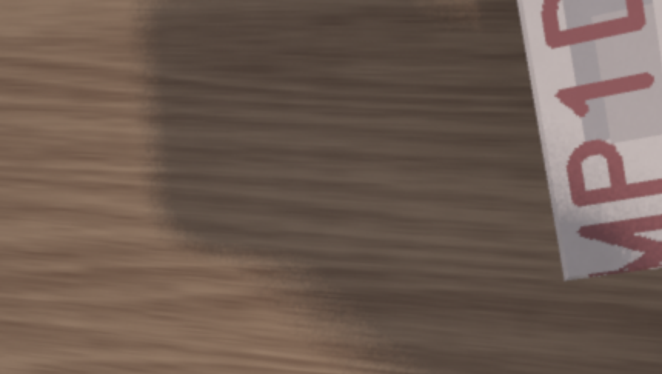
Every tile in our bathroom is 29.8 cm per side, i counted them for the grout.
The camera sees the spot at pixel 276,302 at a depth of 24.8 cm.
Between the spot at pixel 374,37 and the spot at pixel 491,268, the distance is 7.7 cm.
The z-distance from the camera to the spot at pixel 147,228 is 26 cm.
